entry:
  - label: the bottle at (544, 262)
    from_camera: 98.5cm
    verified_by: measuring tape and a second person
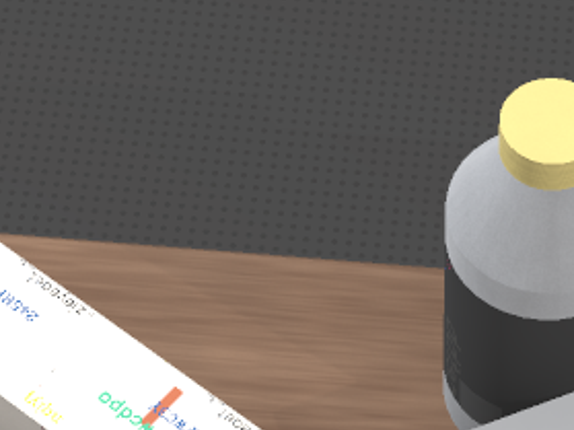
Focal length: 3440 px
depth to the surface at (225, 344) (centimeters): 110
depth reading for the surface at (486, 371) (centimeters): 103.5
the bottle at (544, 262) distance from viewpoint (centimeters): 98.5
